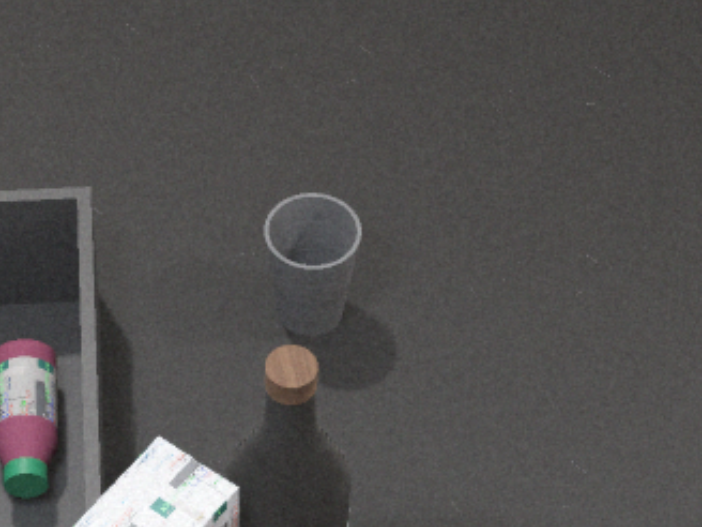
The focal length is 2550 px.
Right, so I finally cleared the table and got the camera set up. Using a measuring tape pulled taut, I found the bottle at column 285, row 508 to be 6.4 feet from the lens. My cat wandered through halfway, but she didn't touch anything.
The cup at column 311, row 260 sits 7.8 feet from the camera.
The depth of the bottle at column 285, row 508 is 6.4 feet.
